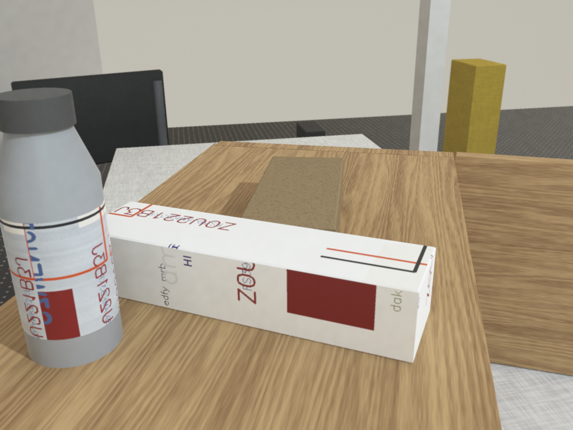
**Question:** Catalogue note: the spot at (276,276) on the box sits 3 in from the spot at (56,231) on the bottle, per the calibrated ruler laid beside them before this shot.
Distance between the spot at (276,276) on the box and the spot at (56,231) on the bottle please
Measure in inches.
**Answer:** 3 in

